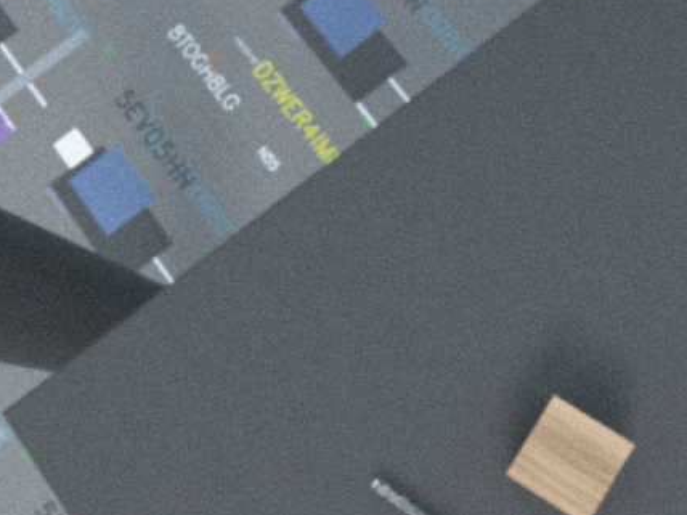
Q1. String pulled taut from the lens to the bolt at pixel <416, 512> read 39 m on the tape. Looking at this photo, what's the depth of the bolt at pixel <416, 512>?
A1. I think there's been a mix-up: it looks like 38.6 centimetres, not 39 m.

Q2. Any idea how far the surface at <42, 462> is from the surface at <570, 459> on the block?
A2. 22.2 centimetres

